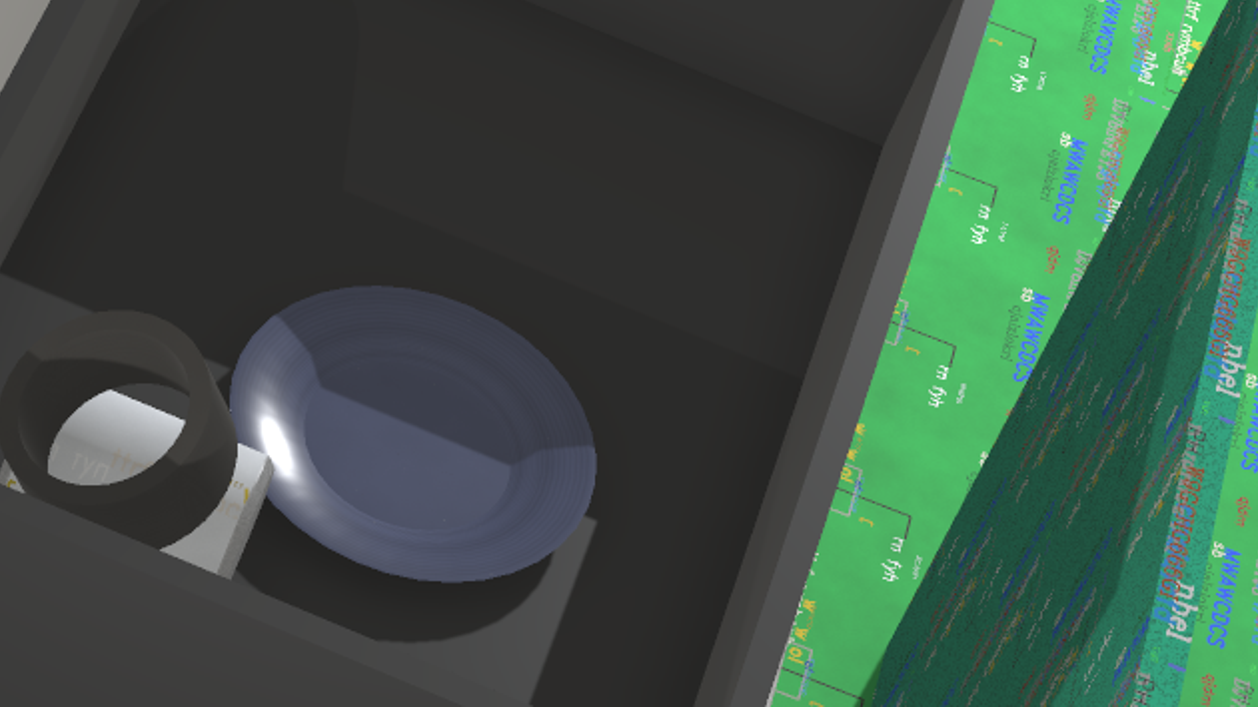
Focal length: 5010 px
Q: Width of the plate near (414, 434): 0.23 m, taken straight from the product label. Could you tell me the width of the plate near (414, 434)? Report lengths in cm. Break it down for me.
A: True span: about 23.0 cm (given)
Answer: 23.0 cm
